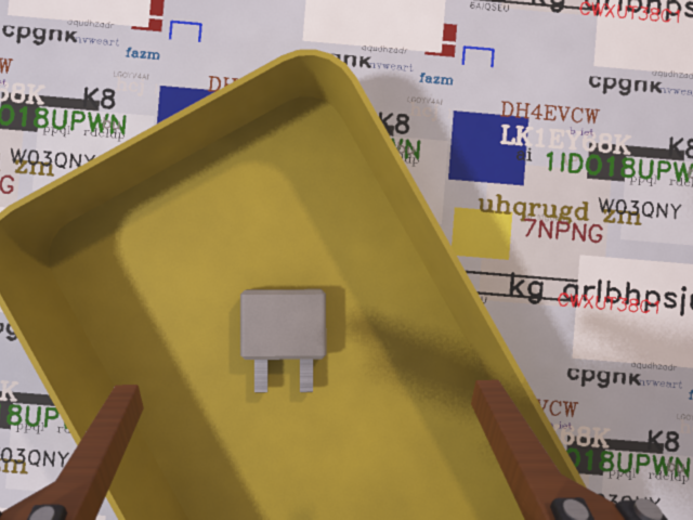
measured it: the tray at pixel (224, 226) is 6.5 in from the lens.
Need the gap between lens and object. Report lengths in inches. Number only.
6.5

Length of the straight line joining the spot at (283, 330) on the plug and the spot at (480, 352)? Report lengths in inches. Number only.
2.9

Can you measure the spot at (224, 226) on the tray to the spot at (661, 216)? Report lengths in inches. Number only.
6.8

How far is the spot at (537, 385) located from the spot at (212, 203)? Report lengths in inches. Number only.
5.7

